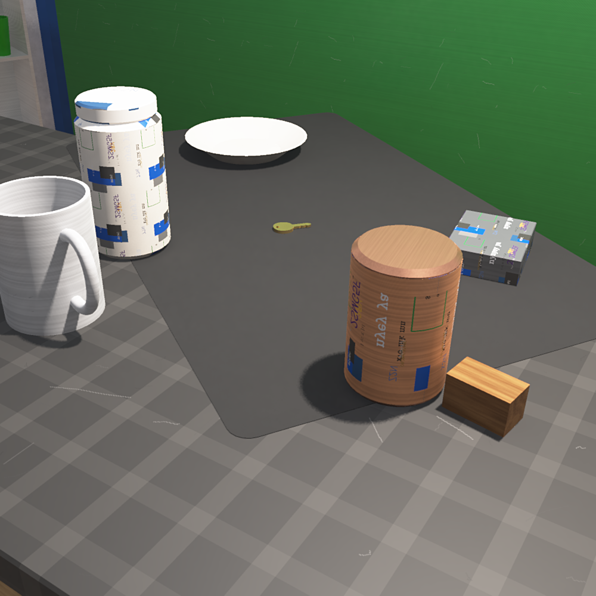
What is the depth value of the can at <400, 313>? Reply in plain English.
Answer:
The camera sees the can at <400, 313> at a depth of 18.8in.
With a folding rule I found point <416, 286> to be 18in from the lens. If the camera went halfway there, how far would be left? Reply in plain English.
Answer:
Going by the figure you gave, it's 9in.
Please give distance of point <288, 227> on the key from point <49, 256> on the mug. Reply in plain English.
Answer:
The straight-line distance between point <288, 227> on the key and point <49, 256> on the mug is 10.7in.
